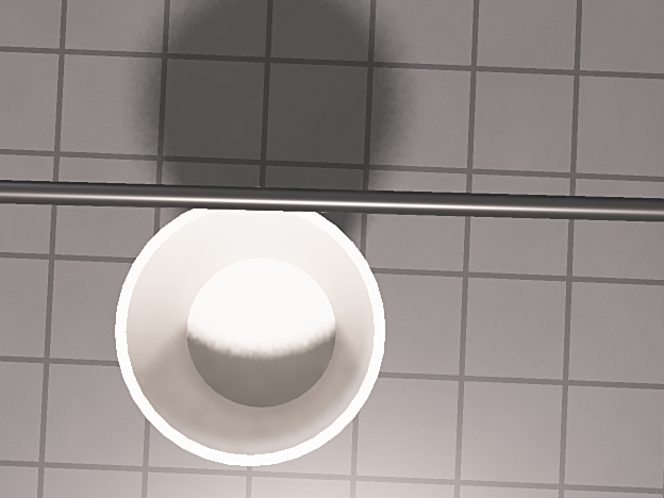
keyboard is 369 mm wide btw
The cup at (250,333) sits 636 mm from the camera.
